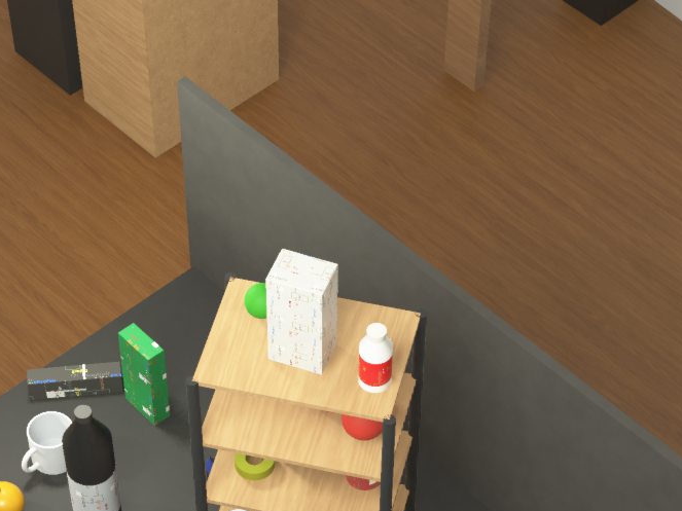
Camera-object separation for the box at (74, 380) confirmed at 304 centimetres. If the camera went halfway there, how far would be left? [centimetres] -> 152 centimetres
